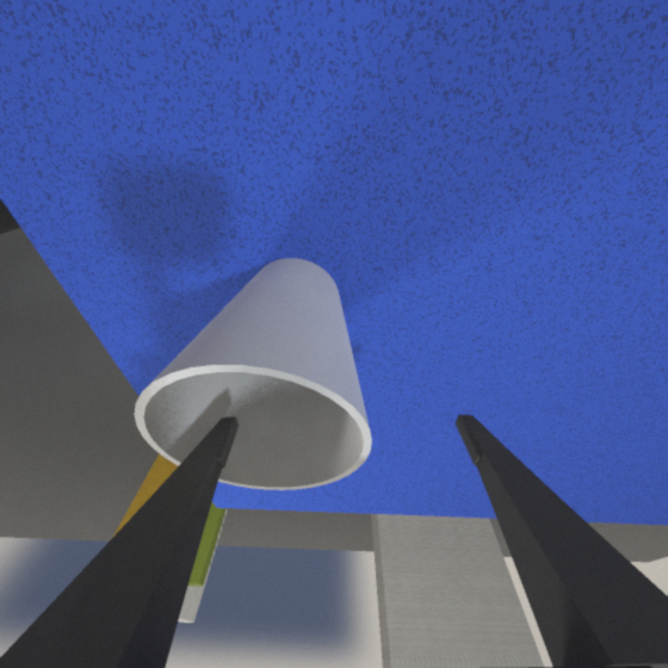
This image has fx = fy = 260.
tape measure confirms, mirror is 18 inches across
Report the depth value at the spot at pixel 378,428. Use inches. About 11.1 inches.
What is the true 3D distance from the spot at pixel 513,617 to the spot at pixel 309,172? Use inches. About 100 inches.
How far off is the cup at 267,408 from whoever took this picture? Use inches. About 6 inches.
